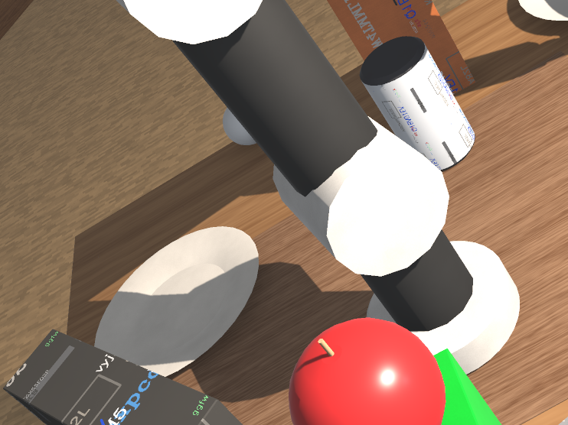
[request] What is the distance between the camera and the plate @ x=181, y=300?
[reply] ~0.953 m
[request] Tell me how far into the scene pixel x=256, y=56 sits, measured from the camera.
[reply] ~0.544 m
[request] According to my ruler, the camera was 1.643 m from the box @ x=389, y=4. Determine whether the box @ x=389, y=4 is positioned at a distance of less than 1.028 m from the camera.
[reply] Nope
